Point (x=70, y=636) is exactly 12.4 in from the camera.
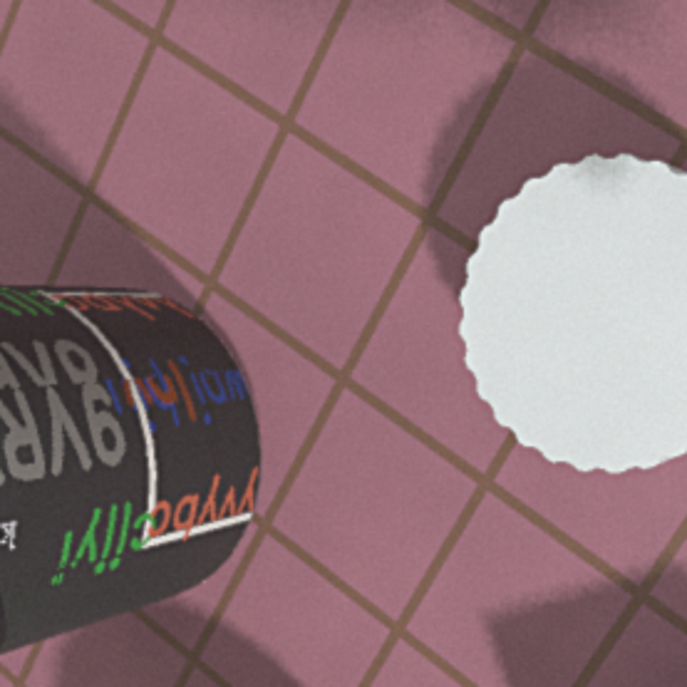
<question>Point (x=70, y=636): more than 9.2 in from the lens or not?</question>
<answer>Yep.</answer>
